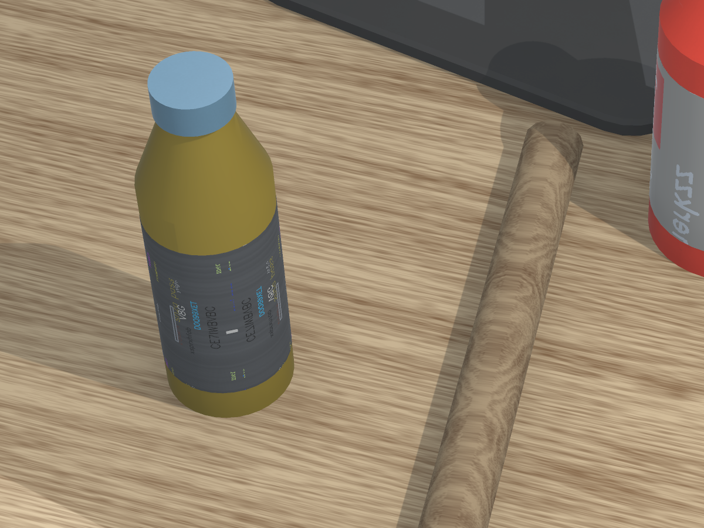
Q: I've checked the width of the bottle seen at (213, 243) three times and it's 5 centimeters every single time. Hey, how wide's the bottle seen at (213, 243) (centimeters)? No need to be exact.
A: 5 centimeters
